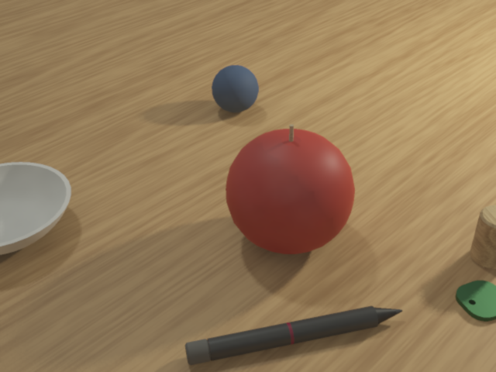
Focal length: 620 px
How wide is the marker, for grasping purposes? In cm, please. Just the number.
1.1
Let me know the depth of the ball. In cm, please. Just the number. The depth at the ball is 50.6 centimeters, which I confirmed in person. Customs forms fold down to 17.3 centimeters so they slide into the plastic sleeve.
50.6
